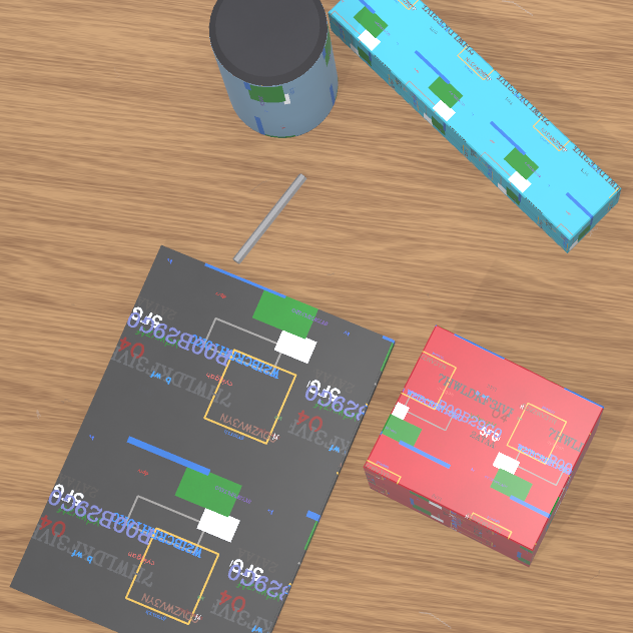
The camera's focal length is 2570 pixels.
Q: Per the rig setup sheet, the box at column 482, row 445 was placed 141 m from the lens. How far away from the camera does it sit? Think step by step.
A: 141 m can't be right, so I'll go by the picture.
True size ≈ 10.5 cm
Edges: (396, 402), (567, 487)
Size in pixels = √((567 − 396)² + (487 − 402)²) = 191 px
Distance = focal length × true size ÷ size in pixels = 2570 × 10.5 ÷ 191 = 141.3 cm
